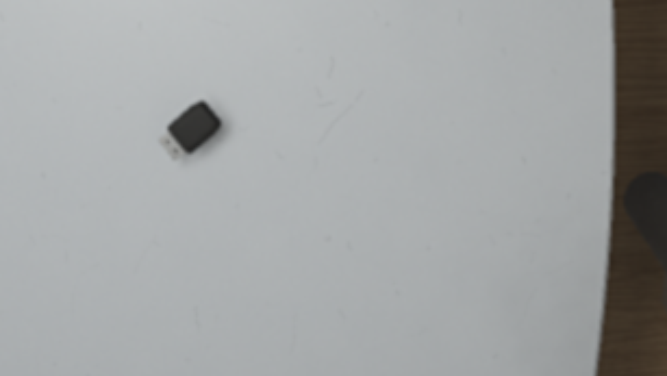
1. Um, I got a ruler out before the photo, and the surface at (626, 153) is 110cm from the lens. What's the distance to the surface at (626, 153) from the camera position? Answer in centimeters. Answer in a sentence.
Along the camera's viewing axis, the surface at (626, 153) is 110 centimeters out.
